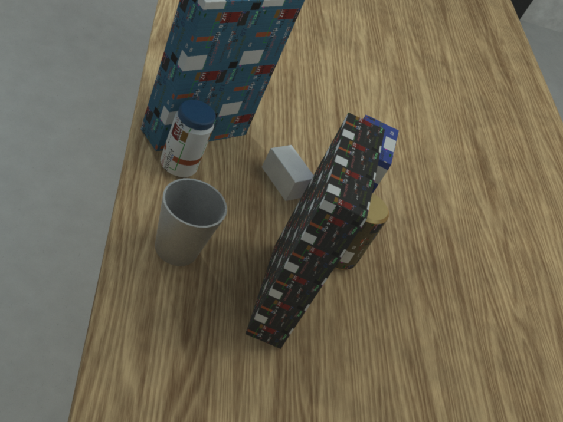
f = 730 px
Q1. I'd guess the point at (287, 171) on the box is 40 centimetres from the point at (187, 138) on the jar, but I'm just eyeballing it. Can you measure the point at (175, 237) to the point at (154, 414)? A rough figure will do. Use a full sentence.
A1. A string stretched from the point at (175, 237) to the point at (154, 414) would measure 24 centimetres.

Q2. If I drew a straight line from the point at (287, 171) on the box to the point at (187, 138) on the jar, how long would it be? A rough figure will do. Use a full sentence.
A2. Between the point at (287, 171) on the box and the point at (187, 138) on the jar, the distance is 18 centimetres.

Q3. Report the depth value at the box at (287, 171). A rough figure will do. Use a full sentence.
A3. The depth of the box at (287, 171) is 120 centimetres.

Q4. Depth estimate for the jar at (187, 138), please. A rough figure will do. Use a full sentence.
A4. The distance from the camera to the jar at (187, 138) is 110 centimetres.

